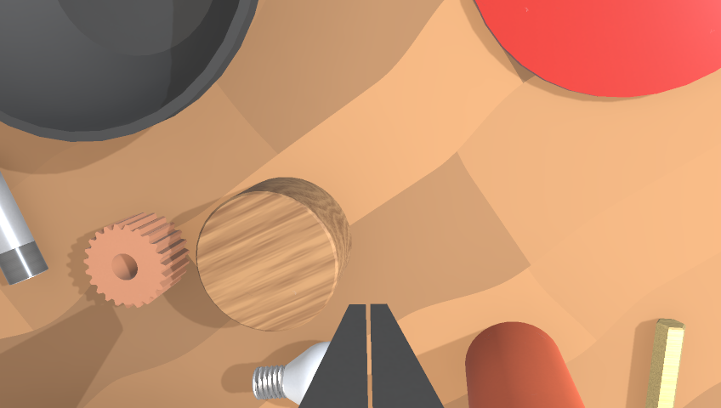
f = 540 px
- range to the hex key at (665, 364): 7.1 in.
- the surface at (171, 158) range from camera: 7.8 in.
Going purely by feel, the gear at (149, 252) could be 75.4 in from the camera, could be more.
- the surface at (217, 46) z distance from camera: 6.8 in.
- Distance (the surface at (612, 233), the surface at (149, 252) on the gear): 6.3 in.
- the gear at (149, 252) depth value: 7.4 in.
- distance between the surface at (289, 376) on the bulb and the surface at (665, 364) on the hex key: 5 in.
